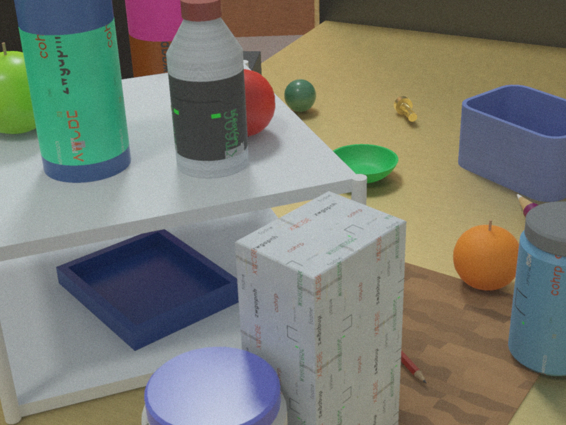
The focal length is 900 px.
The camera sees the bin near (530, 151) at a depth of 94.2 cm.
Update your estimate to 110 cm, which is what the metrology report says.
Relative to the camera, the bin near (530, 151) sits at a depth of 110 cm.
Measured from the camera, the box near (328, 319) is 62.8 cm away.
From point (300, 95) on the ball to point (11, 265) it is 54.6 cm.
